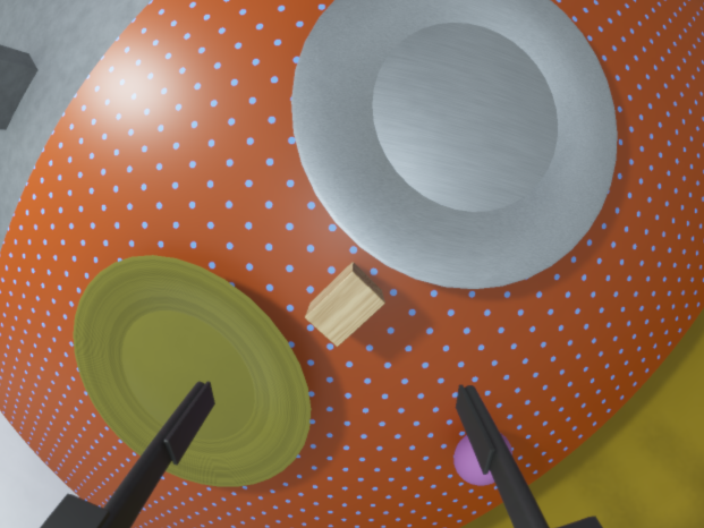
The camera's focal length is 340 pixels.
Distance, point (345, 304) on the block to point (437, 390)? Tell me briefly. Straight line: 0.128 metres.
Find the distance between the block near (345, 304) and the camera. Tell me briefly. Close to 0.232 metres.
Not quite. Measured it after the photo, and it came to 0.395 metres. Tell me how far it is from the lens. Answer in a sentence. It's 0.395 metres away.
